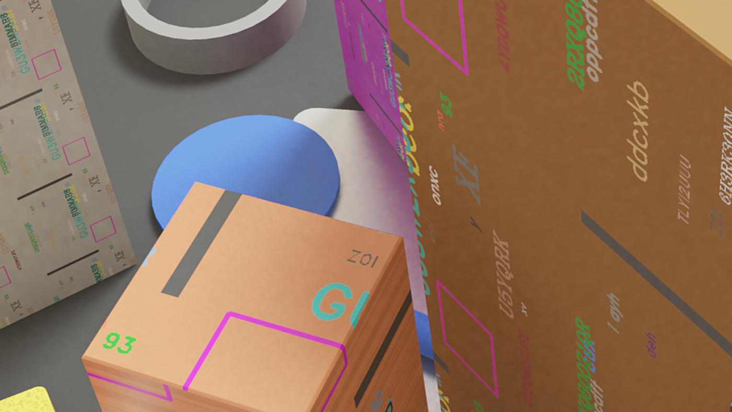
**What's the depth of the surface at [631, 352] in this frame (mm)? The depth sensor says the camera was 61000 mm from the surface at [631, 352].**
That 61000 mm doesn't fit this picture. I'd estimate 507 mm.

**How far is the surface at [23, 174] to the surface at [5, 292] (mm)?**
Roughly 66 mm in a straight line.

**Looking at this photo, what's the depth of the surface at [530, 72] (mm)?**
Around 469 mm.

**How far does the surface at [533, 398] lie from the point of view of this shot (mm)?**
Roughly 596 mm.

